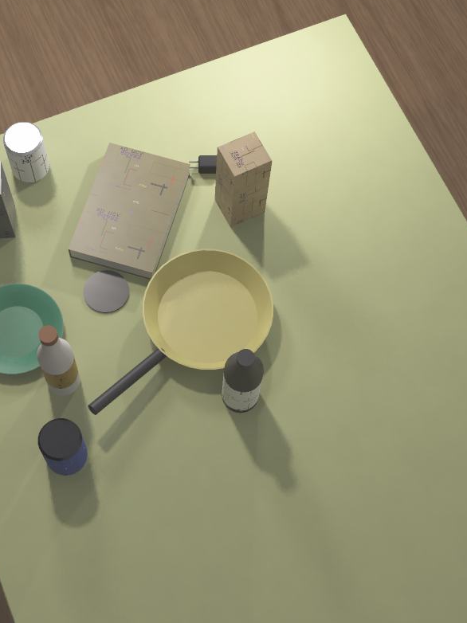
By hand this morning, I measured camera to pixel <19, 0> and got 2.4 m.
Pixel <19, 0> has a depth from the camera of 2.4 m.
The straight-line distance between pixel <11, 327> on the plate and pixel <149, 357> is 0.21 m.
